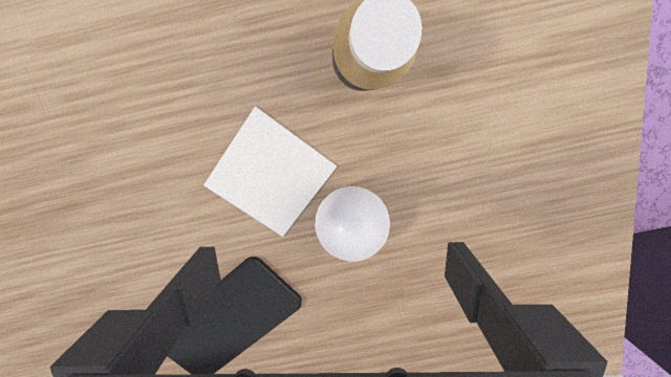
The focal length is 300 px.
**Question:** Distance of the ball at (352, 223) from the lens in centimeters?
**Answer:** Approximately 20 cm

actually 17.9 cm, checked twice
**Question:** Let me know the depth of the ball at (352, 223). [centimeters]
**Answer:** 17.9 cm

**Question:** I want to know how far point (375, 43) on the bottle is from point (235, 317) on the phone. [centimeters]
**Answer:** Approximately 23.3 cm

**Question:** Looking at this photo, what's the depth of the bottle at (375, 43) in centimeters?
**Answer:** Approximately 11.3 cm

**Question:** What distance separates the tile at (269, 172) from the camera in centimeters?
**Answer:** Approximately 21.5 cm

